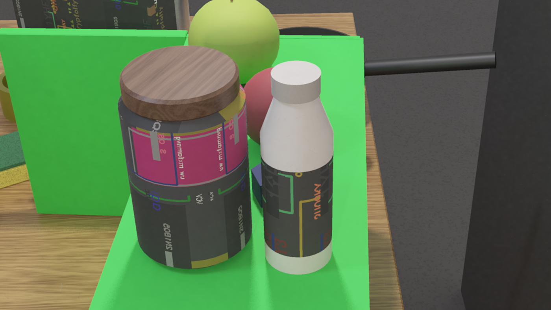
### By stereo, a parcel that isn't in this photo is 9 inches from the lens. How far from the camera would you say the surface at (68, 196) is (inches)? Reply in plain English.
The camera sees the surface at (68, 196) at a depth of 39.3 inches.

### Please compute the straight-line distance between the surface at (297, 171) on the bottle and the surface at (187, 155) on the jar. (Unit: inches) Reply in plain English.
The straight-line distance between the surface at (297, 171) on the bottle and the surface at (187, 155) on the jar is 2.7 inches.

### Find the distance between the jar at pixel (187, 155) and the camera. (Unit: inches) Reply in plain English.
Along the camera's viewing axis, the jar at pixel (187, 155) is 20.3 inches out.

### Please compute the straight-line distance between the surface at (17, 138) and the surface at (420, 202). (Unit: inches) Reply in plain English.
The distance from the surface at (17, 138) to the surface at (420, 202) is 48.7 inches.

